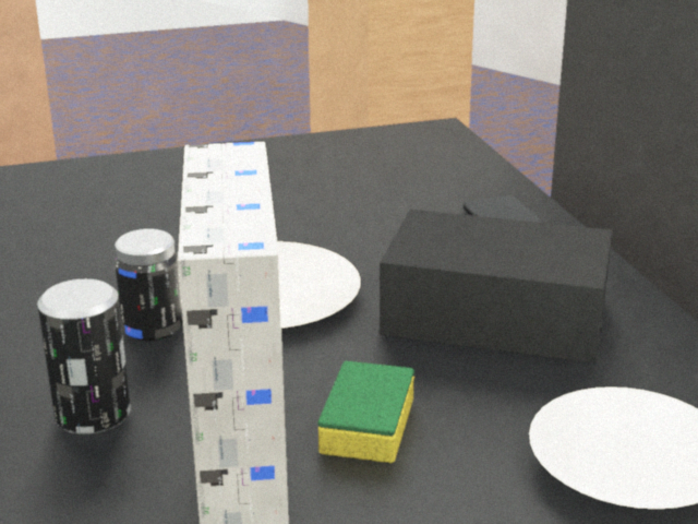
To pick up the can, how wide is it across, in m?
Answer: Around 0.064 m.
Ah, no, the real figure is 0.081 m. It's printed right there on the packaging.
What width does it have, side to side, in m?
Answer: 0.081 m.
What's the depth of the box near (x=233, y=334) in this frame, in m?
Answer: Around 0.885 m.
